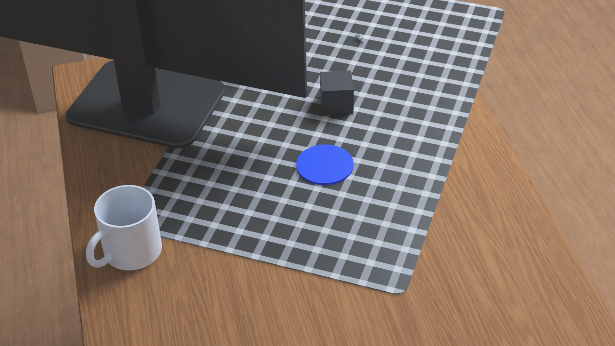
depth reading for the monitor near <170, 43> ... 1.6 m.
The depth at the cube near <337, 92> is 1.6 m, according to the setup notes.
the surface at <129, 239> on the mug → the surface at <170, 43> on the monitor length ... 0.3 m.
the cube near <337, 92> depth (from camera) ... 1.6 m.
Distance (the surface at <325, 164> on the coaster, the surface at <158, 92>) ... 0.3 m.
